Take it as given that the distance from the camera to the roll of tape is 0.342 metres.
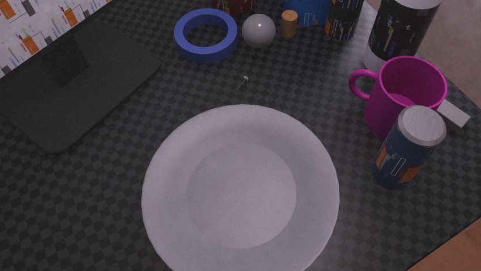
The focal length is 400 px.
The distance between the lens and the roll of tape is 0.342 metres.
